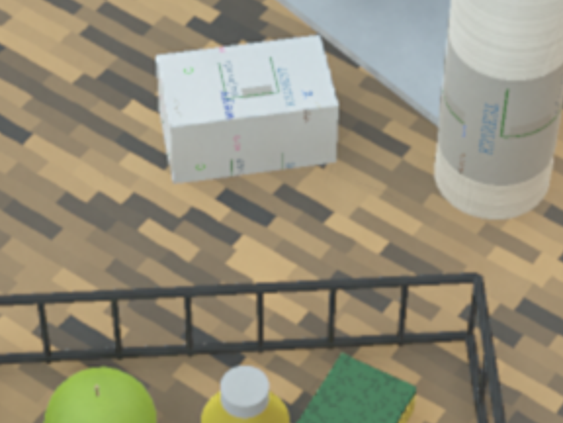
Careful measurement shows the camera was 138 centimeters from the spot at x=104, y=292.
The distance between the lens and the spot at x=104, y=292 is 138 centimeters.
